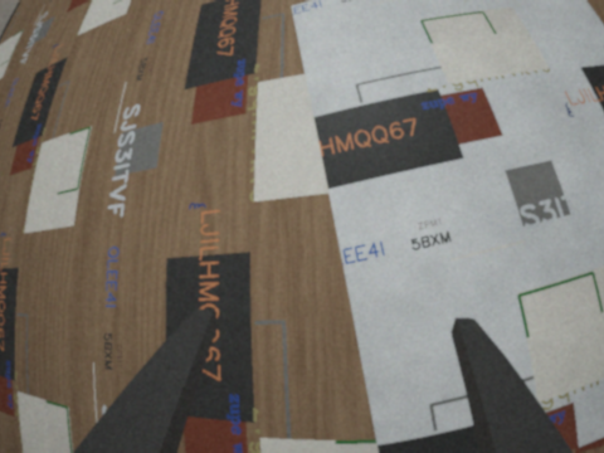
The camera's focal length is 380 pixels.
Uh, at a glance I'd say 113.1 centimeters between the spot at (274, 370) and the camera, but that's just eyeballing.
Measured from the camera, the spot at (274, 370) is 17.4 centimeters away.
